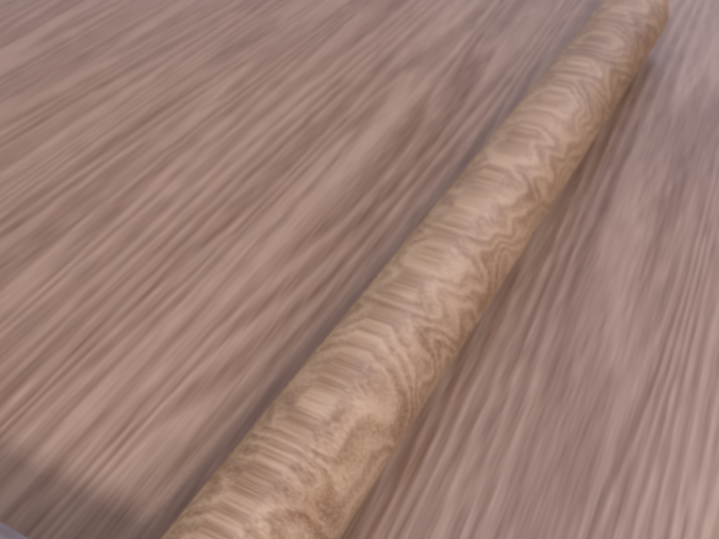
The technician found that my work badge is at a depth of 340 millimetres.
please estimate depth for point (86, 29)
about 355 millimetres
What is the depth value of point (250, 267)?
about 224 millimetres
